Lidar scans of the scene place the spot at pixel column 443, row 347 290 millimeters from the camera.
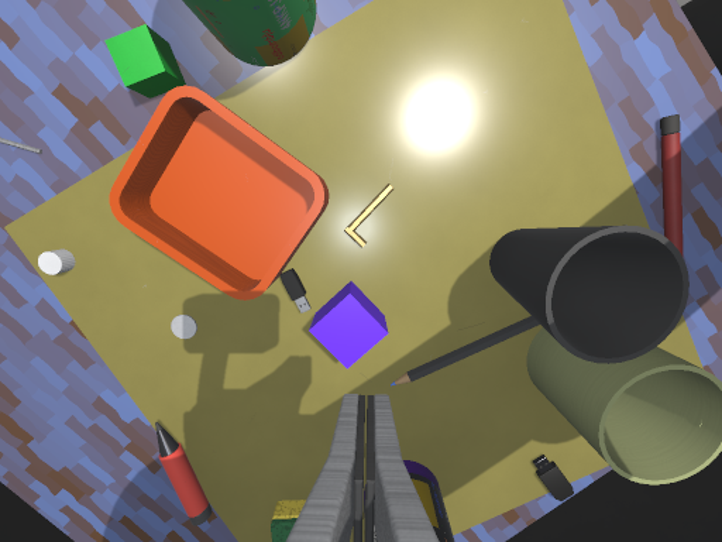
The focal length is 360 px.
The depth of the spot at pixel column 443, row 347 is 290 millimeters.
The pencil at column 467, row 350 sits 281 millimeters from the camera.
